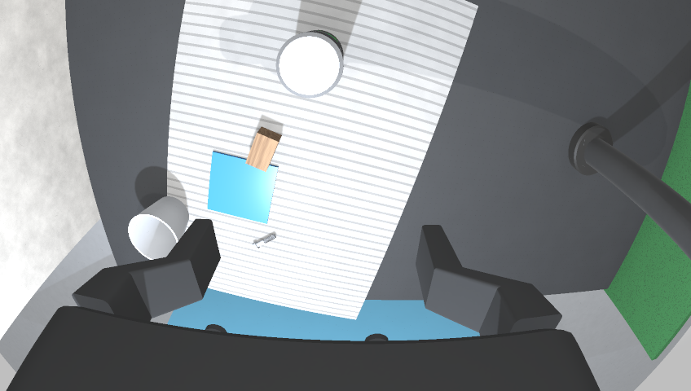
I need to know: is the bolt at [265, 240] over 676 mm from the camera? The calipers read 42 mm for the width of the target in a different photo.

no

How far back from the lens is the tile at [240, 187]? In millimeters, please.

504

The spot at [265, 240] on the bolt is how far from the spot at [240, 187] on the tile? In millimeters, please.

99

